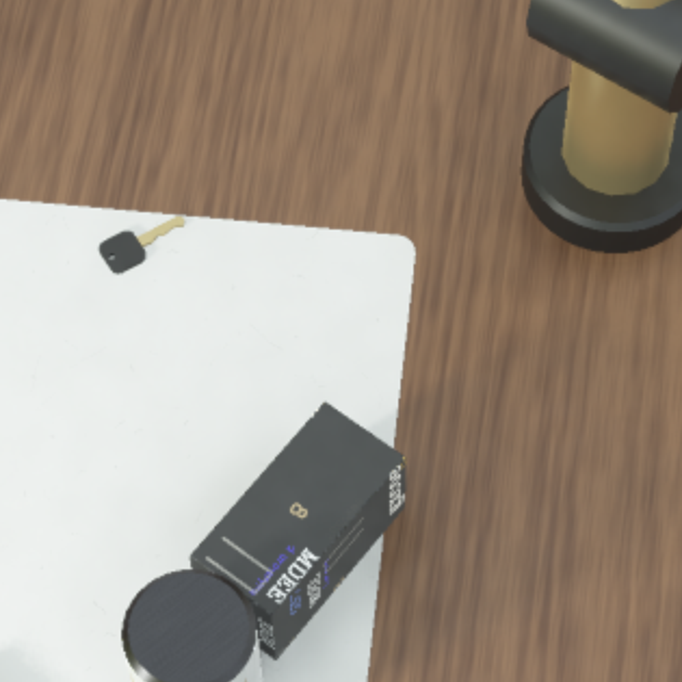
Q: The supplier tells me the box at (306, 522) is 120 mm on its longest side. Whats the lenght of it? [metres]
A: 0.12 metres.
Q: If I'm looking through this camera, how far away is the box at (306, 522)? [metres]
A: 1.46 metres.
